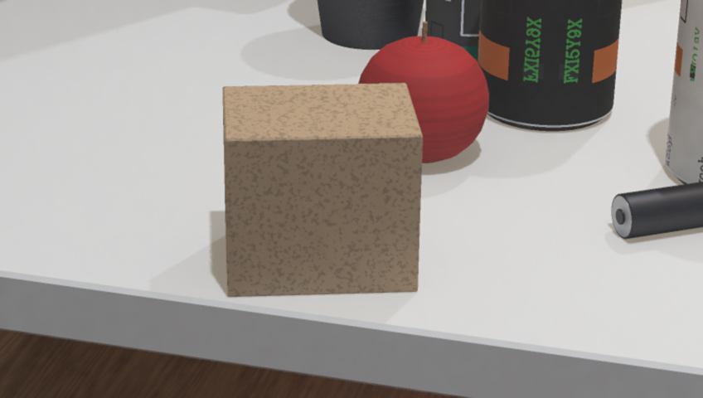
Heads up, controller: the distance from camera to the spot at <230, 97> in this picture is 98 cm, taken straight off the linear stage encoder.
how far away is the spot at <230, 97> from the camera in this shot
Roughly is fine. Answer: 98 cm
